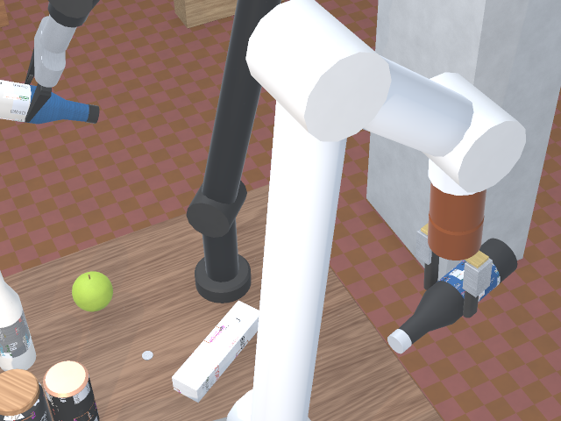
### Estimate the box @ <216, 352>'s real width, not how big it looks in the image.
0.05 metres

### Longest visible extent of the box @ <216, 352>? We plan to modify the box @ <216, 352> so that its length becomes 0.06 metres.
0.19 metres

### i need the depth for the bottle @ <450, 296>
1.42 metres

